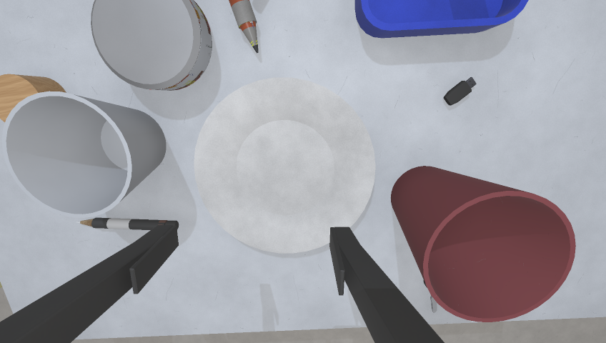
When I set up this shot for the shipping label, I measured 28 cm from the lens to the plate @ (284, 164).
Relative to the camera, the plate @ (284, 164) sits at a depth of 28 cm.
